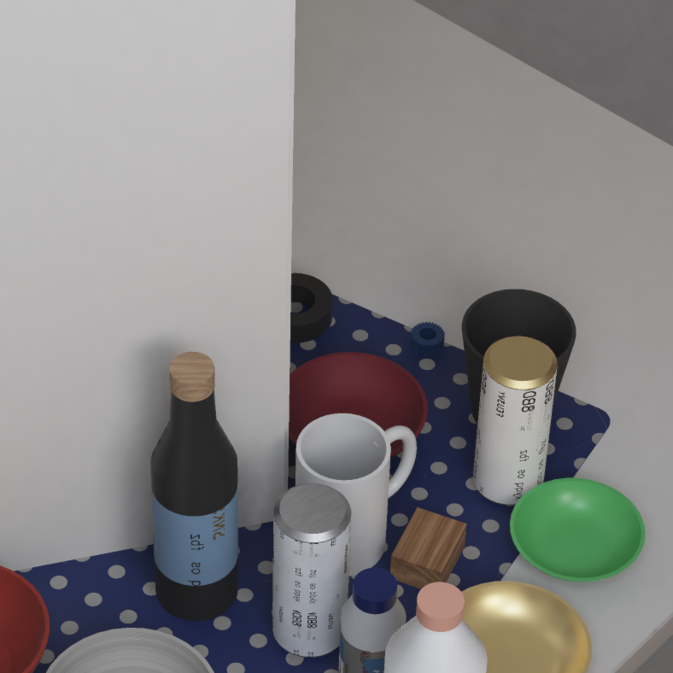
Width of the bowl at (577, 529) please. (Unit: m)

about 0.1 m

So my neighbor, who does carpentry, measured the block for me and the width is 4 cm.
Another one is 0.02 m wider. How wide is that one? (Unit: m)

0.06 m

